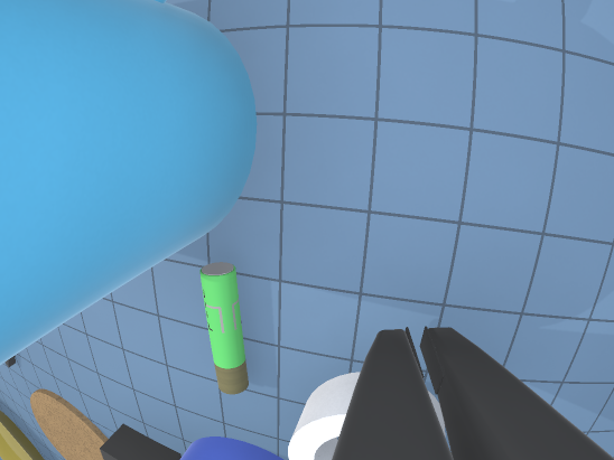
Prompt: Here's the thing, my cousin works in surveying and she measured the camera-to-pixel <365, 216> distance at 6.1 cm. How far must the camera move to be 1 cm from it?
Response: That comes to 5.1 cm.

